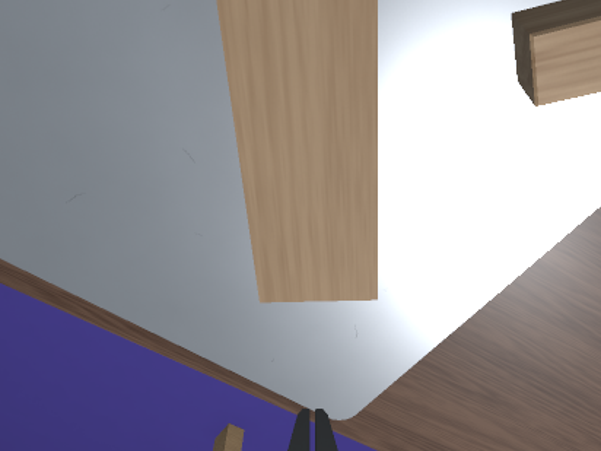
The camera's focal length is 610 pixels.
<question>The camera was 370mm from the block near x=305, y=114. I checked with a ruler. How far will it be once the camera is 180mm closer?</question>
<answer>That would be 190mm.</answer>
